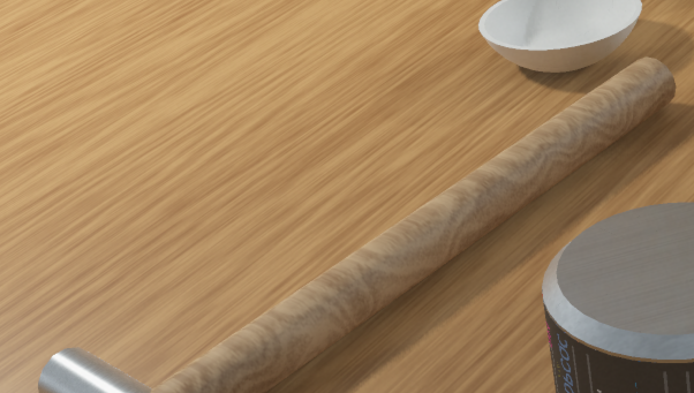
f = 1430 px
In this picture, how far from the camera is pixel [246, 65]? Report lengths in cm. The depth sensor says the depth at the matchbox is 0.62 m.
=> 81.3cm.
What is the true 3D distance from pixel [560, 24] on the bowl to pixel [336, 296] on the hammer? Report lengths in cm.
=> 28cm.
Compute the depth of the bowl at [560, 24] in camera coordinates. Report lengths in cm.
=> 76.6cm.
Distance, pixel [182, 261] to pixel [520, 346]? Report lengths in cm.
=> 17.3cm.
